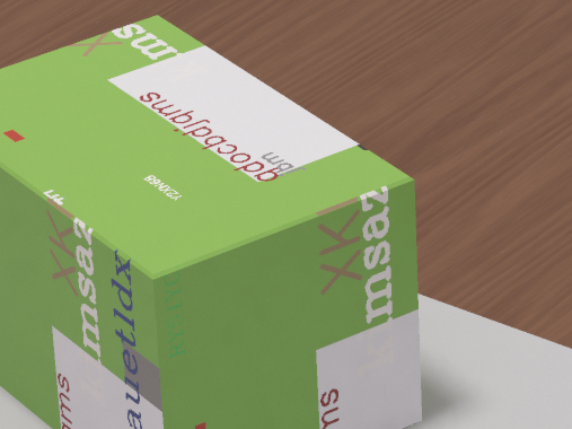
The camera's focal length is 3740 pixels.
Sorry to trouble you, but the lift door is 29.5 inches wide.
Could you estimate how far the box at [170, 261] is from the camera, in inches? 34.2 inches
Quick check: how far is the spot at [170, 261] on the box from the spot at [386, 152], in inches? 85 inches
